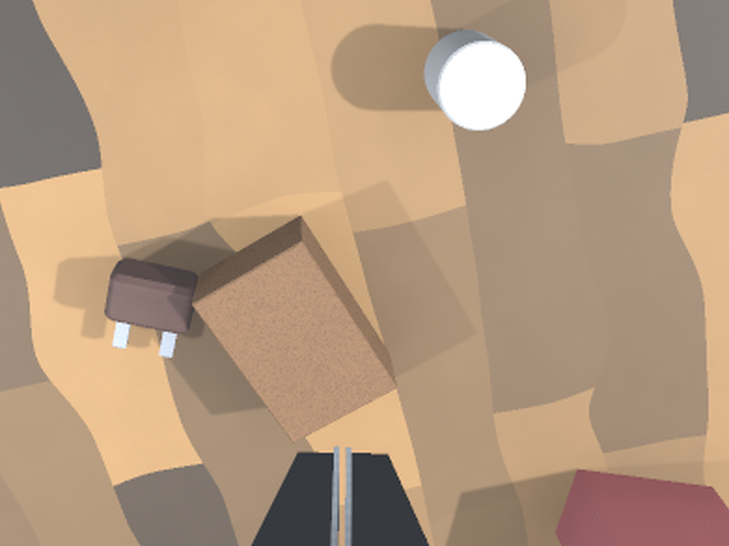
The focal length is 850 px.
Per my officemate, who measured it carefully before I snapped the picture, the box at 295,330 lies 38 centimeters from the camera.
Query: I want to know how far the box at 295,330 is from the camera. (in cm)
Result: 38cm.
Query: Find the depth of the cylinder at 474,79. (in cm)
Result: 34.2cm.
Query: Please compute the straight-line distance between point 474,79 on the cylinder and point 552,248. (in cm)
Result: 10.8cm.
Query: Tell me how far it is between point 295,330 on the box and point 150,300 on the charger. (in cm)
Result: 6.7cm.
